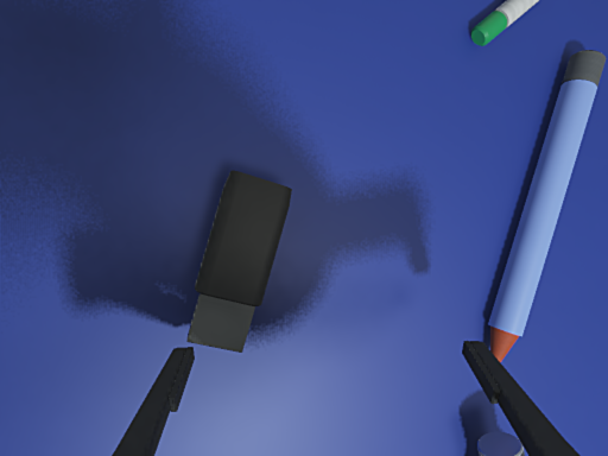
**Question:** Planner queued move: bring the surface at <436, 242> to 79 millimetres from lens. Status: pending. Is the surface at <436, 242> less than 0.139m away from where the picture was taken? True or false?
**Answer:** false

